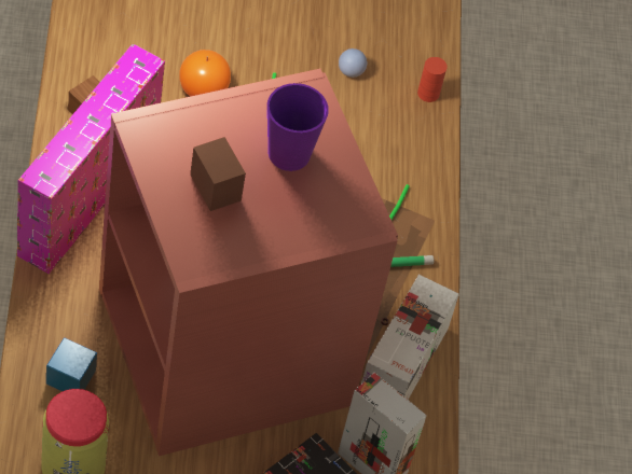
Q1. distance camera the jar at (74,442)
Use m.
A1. Close to 2.77 metres.

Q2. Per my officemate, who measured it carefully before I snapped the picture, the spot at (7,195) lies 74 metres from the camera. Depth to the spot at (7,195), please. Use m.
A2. That 74 metres doesn't fit this picture. I'd estimate 3.95 metres.

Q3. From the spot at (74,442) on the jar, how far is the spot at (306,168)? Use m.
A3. I'd say 0.45 metres.

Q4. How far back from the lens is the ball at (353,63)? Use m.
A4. Its depth is about 3.3 metres.

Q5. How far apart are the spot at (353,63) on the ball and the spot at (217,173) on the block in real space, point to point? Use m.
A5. Roughly 0.71 metres.

